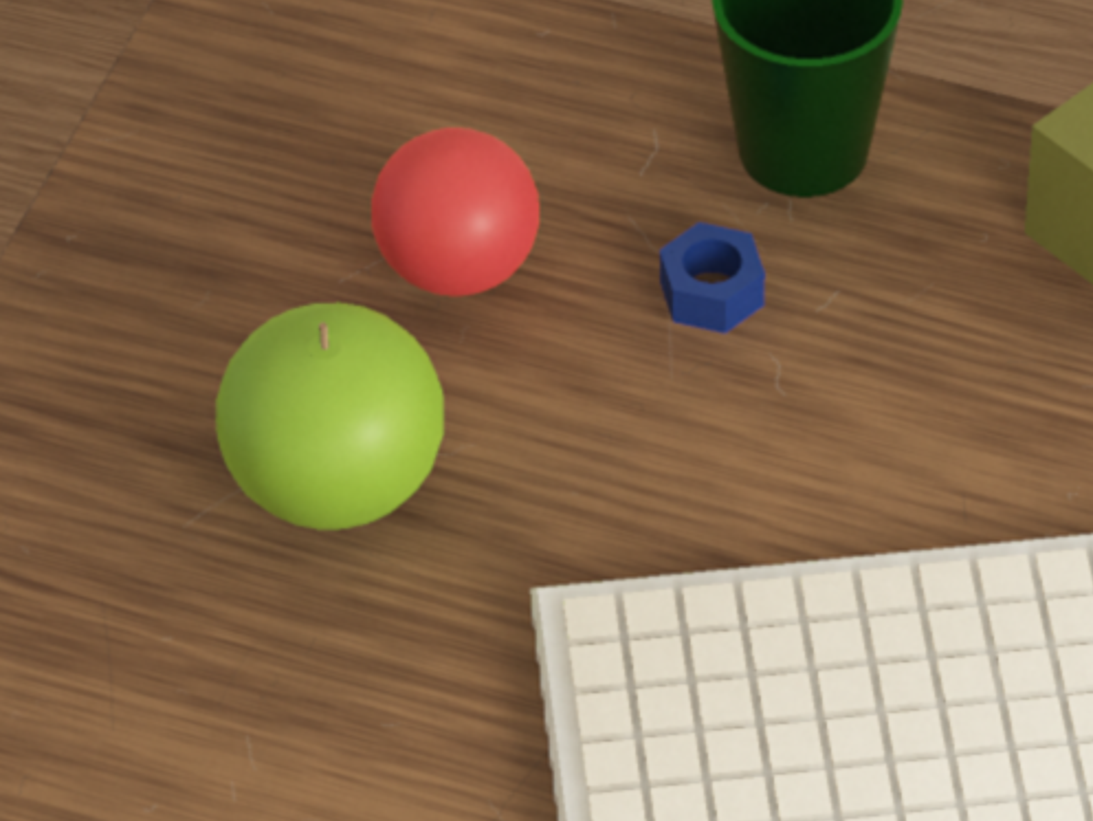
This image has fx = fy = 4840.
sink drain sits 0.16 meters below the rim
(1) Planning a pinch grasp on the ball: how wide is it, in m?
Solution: 0.06
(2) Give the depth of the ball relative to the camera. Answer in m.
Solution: 1.61
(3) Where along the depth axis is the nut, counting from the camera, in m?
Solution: 1.65
